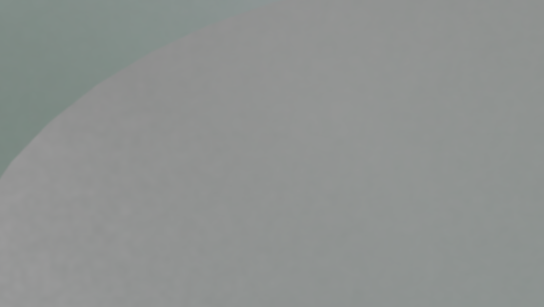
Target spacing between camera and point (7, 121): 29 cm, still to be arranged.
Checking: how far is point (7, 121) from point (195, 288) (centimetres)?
5.3 cm

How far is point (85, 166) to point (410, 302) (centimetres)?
6.1 cm

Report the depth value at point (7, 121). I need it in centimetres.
33.4 cm

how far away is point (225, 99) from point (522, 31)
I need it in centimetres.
4.5 cm

